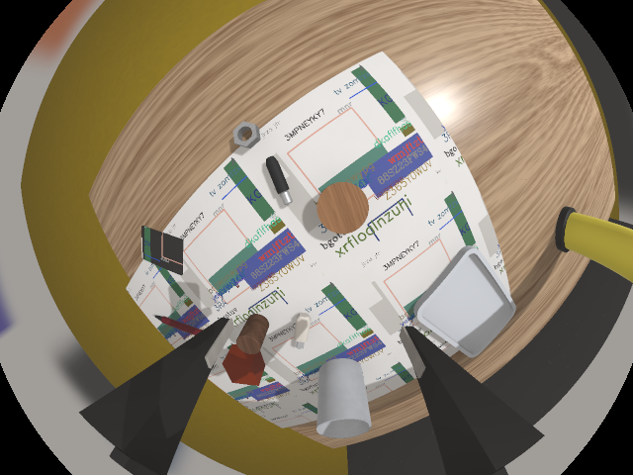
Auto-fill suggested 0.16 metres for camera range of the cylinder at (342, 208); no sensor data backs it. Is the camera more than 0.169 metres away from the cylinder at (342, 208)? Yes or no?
yes
